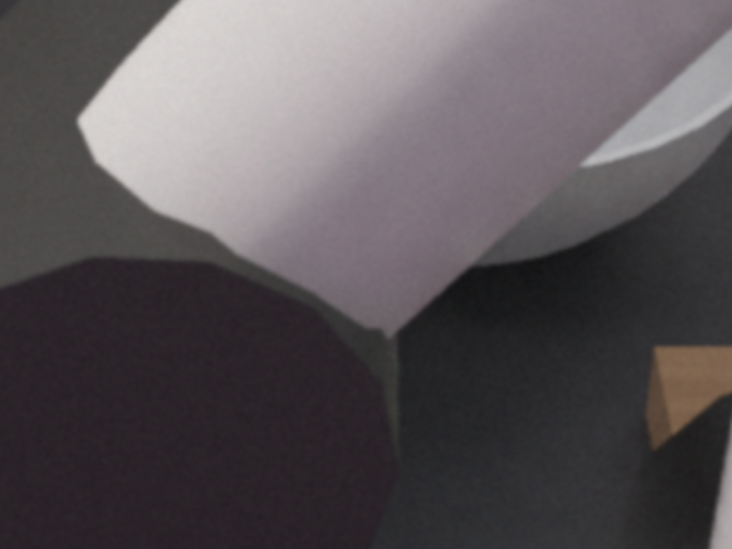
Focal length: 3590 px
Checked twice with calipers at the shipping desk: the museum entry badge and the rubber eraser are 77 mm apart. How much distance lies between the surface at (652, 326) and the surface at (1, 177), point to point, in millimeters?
Looks like 413 mm.
